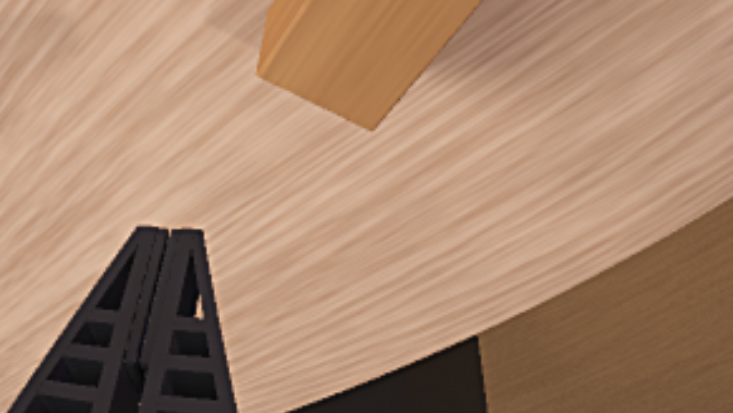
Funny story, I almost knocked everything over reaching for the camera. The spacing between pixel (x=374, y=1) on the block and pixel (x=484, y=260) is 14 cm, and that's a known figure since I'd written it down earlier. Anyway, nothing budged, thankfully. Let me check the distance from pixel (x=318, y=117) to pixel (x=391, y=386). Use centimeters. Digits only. 83.4
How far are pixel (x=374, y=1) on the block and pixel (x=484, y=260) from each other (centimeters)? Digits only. 14
